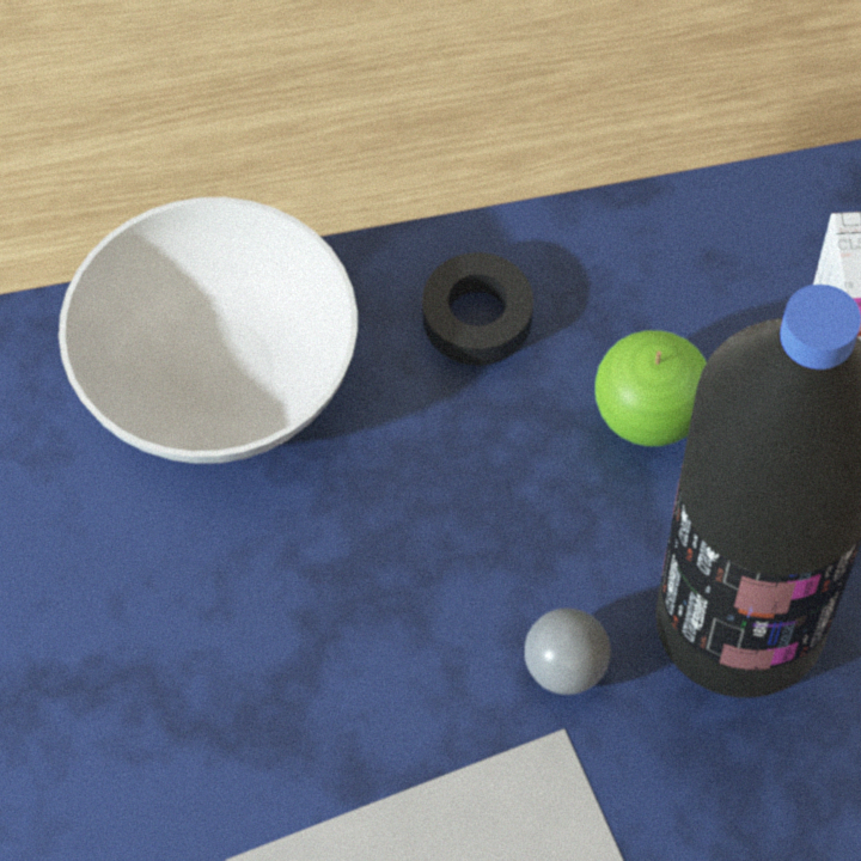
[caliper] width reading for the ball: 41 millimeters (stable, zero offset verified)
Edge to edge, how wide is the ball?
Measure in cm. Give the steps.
Real size ≈ 4.1 cm (your figure)
There's nothing to calculate: the width is 4.1 cm.
